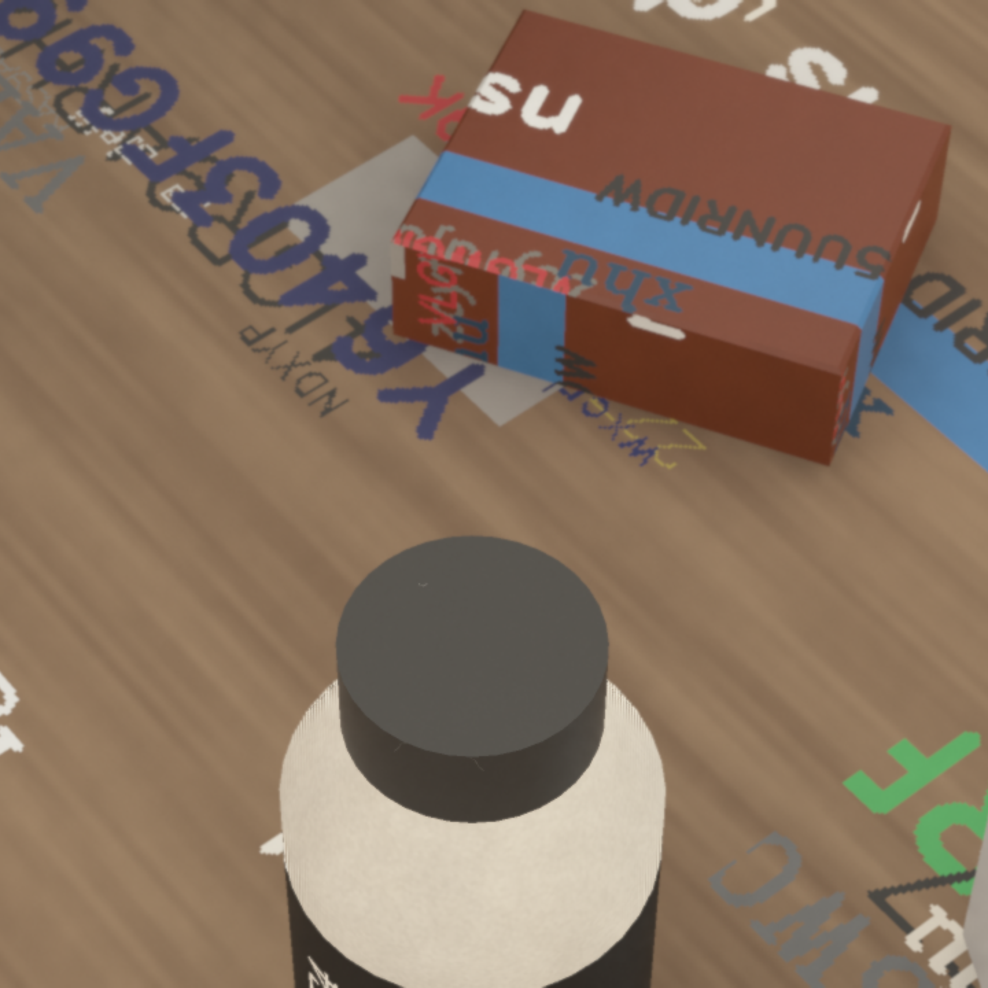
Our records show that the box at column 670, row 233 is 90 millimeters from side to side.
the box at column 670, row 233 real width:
90 millimeters
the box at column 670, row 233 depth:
605 millimeters
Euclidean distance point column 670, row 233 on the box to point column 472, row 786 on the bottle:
195 millimeters
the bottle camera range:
435 millimeters
